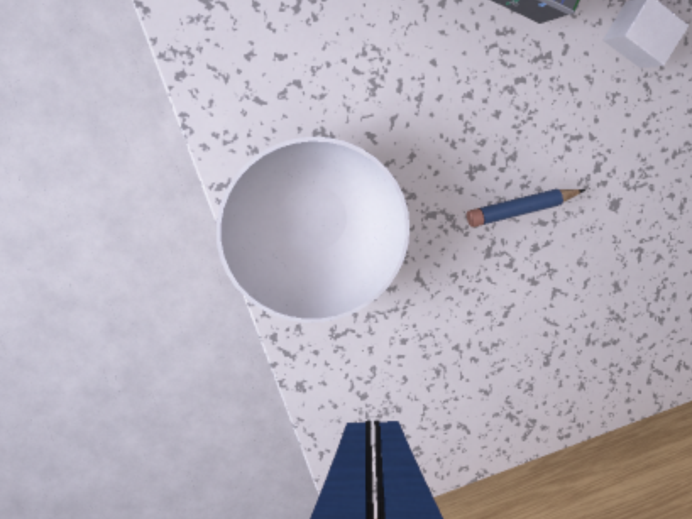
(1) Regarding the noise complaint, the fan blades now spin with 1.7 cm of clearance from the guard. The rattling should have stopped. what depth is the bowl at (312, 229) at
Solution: About 37.8 cm
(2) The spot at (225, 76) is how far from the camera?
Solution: About 33.8 cm
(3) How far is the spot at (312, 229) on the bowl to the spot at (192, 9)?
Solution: About 17.9 cm
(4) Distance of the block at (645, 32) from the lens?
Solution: About 33.2 cm
